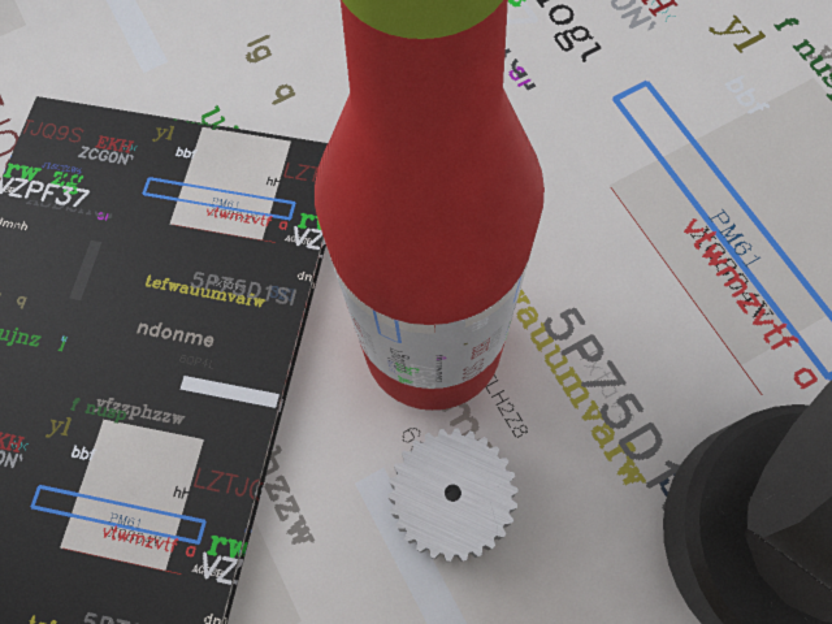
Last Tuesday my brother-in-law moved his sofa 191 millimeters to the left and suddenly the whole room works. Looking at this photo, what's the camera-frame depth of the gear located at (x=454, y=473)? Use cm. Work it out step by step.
Real size ≈ 4.7 cm
Edges: (388, 495), (514, 495)
Apparent size = 514 − 388 = 126 px
Focal length ≈ 750 px
Depth = focal length × real size ÷ apparent size = 750 × 4.7 ÷ 126 = 28.0 cm
